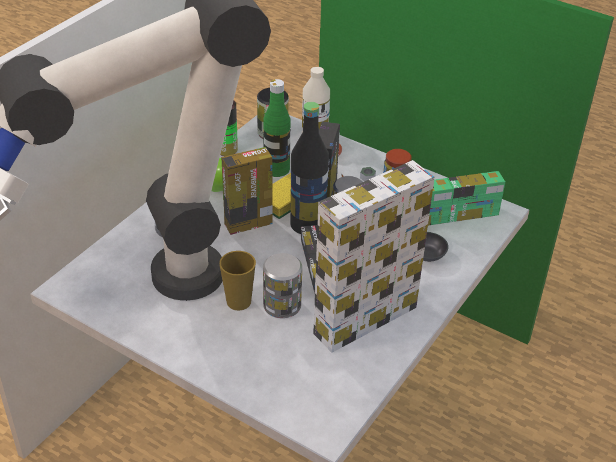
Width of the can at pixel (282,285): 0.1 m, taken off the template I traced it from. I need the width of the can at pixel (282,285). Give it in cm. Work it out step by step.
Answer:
Actual size ≈ 10.0 cm (from the question)
So the width is 10.0 cm.
